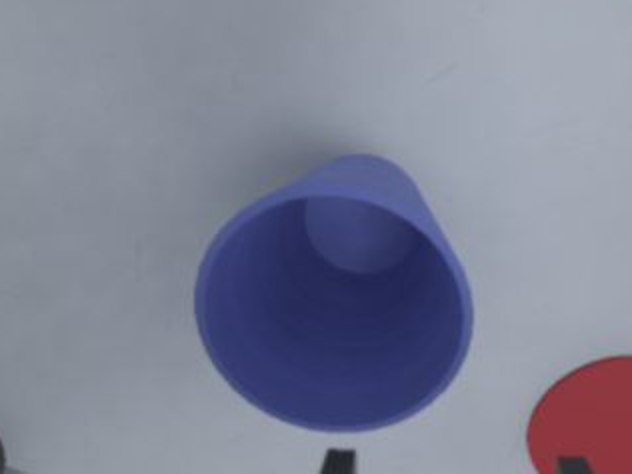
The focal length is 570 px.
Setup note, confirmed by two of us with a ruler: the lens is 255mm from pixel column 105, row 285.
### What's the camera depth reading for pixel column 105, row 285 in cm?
25.5

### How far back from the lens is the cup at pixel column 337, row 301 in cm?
21.1

